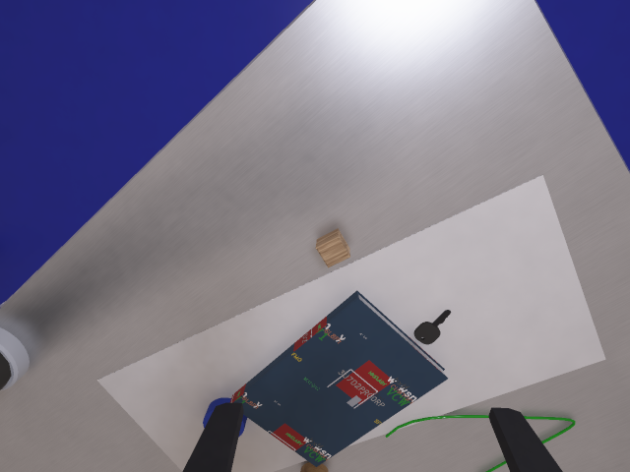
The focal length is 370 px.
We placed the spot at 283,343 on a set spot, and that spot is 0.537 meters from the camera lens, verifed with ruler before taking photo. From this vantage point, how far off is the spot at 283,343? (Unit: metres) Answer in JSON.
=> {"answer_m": 0.537}
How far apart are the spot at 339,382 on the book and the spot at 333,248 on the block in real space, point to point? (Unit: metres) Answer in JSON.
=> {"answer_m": 0.213}
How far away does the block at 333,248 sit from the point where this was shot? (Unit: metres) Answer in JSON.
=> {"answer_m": 0.445}
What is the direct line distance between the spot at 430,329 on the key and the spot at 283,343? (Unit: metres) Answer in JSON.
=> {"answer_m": 0.205}
